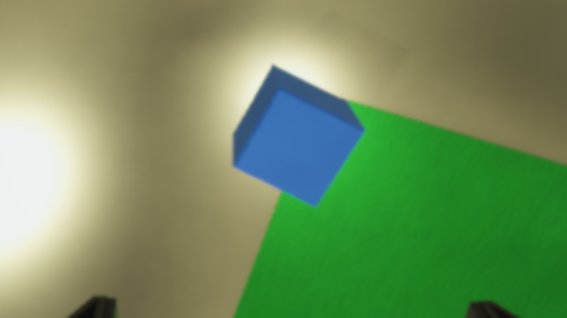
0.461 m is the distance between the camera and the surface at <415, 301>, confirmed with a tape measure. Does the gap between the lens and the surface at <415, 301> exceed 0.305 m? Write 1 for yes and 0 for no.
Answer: 1
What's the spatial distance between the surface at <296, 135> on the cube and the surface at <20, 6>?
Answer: 0.198 m
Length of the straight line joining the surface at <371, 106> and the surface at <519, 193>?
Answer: 0.124 m
